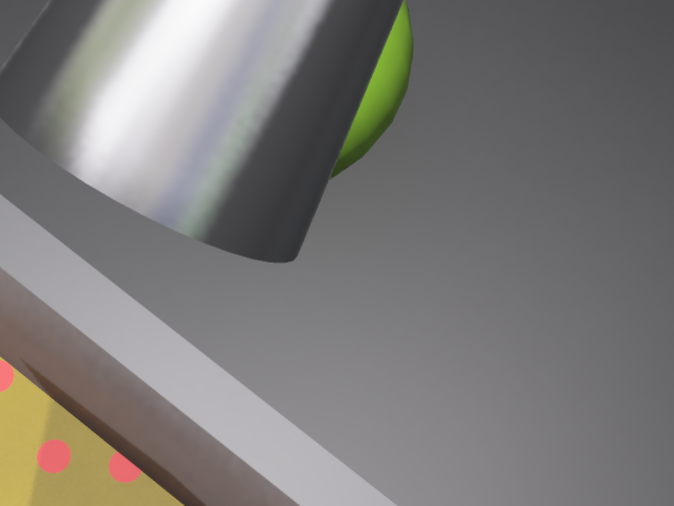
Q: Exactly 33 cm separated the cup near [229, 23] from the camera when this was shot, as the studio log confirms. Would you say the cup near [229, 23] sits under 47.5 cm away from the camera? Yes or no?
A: yes
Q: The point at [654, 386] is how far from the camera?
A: approx. 44.2 cm
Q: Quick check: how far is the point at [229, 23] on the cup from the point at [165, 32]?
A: approx. 1.2 cm
